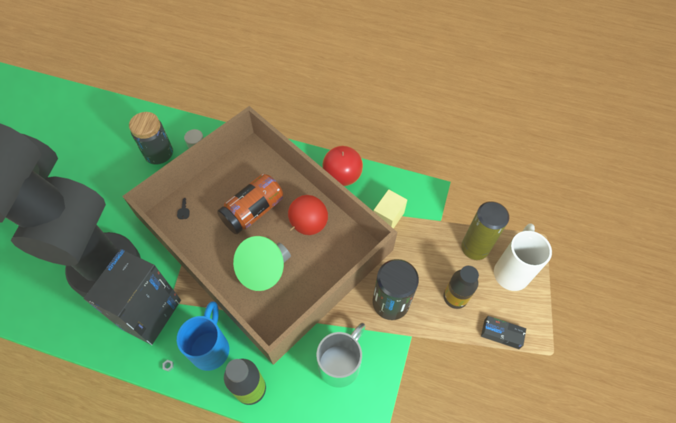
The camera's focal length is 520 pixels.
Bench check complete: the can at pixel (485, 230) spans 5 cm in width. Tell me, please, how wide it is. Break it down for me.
True size: about 5.0 cm (given)
So the width is 5.0 cm.
